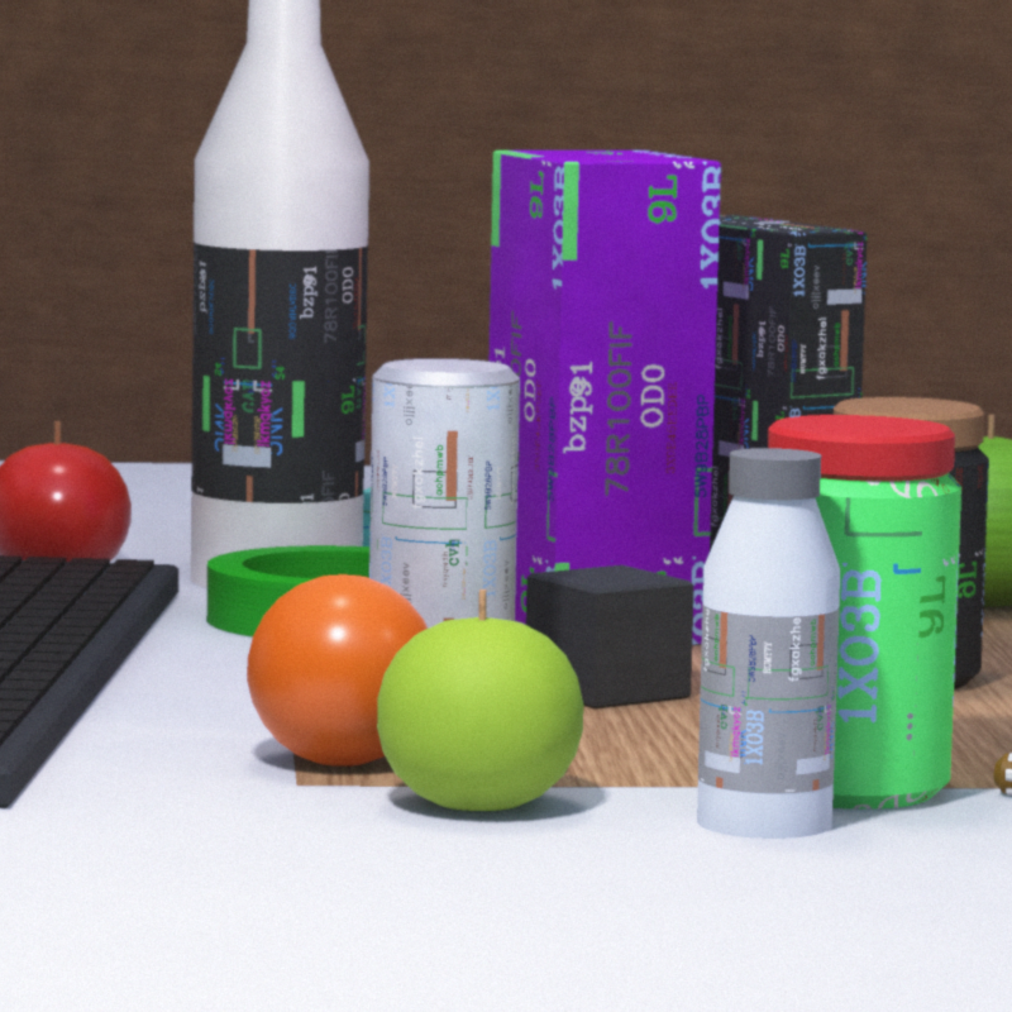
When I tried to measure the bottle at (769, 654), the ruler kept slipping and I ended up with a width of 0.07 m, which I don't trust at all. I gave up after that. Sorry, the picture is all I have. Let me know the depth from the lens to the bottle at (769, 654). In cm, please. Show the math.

Physical size ~ 4.4 cm
Edge pixels: (702, 641), (836, 645)
Size in the image = sqrt((836 - 702)**2 + (645 - 641)**2) = 134 px
Focal length ~ 4190 px
Distance from the camera = focal length * physical size / size in the image = 4190 * 4.4 / 134 = 137.6 cm
